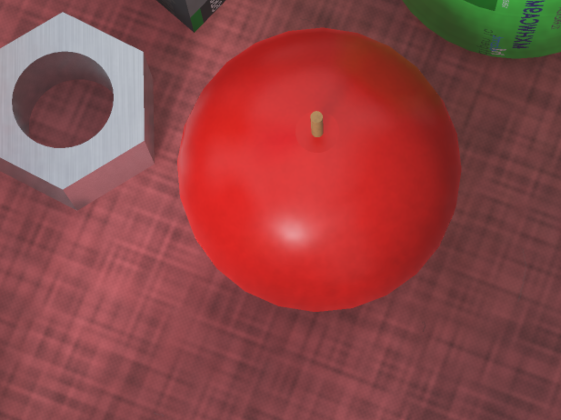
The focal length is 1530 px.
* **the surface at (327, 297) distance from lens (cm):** 33.4
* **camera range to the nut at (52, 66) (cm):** 37.7
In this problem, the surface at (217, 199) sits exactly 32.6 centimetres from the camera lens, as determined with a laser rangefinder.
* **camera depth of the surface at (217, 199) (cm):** 32.6
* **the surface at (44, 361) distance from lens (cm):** 36.9
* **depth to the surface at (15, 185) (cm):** 38
